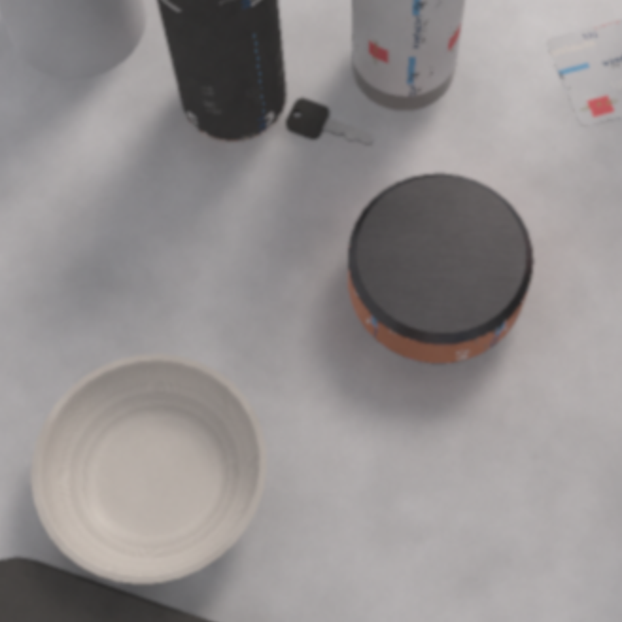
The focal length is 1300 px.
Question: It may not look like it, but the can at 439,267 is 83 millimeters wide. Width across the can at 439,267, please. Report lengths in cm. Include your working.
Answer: True span ≈ 8.3 cm, as given
So the width is 8.3 cm.
